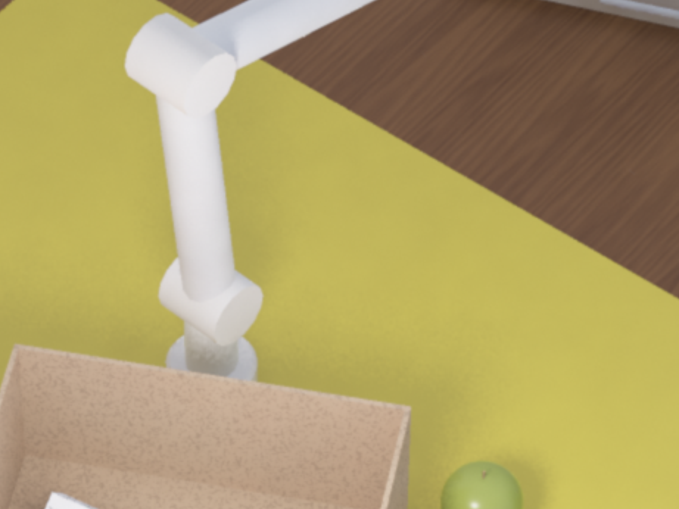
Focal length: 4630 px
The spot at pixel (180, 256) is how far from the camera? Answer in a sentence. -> It's about 15.1 feet away.
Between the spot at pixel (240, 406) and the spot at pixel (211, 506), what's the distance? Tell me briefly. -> Estimated: 0.4 feet.
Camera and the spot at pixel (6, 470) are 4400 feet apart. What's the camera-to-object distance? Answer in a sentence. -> Roughly 15.2 feet. The 4400 feet figure must have the wrong number or unit.
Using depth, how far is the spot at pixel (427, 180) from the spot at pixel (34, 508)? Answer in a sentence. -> That's roughly 2 feet.
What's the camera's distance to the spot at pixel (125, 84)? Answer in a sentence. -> It's 16.6 feet away.
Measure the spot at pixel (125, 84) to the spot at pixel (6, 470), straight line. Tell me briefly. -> roughly 2 feet
